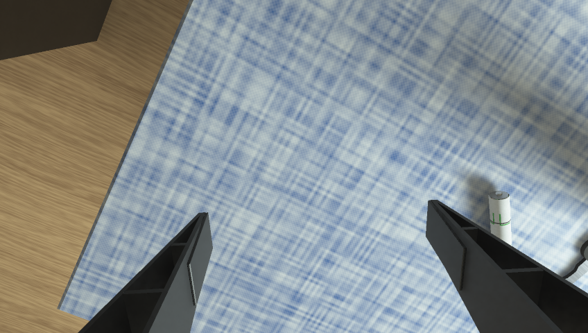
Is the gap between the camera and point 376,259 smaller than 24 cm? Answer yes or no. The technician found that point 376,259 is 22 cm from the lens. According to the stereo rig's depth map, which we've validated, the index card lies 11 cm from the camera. Yes
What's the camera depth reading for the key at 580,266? 22 cm
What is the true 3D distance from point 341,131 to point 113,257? 13 cm
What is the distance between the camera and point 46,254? 87 cm
